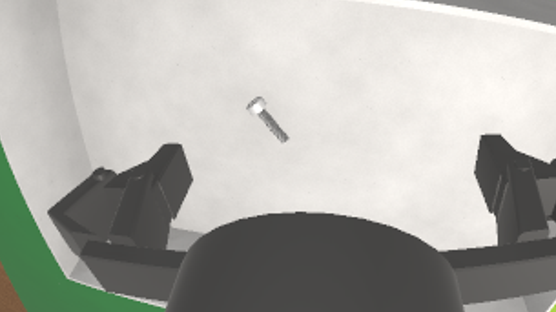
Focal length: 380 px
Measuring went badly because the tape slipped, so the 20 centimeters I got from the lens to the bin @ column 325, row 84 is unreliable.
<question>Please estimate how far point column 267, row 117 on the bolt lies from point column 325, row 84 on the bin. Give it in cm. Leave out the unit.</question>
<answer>3.3</answer>
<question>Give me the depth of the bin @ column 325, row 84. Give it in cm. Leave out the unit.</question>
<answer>18</answer>
